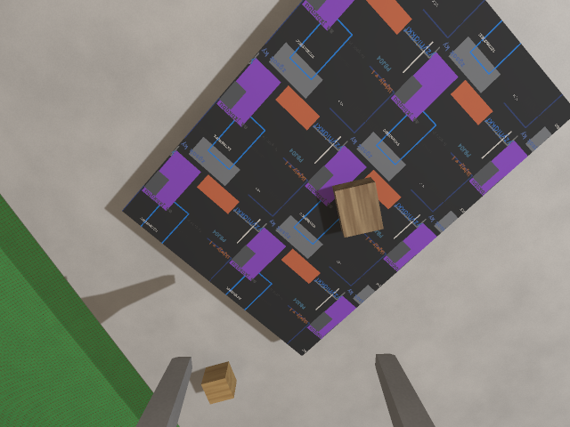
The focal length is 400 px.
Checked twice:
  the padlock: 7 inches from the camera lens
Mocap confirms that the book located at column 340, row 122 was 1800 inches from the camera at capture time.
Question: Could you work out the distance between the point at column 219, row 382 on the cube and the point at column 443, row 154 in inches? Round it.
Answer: 9 inches

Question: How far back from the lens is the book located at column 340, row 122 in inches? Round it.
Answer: Roughly 9 inches. The 1800 inches figure must have the wrong number or unit.

